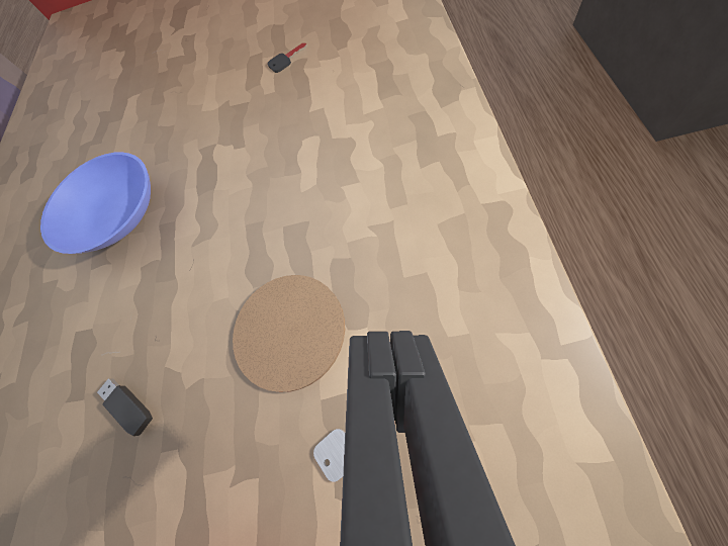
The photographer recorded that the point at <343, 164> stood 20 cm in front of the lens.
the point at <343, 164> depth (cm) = 20
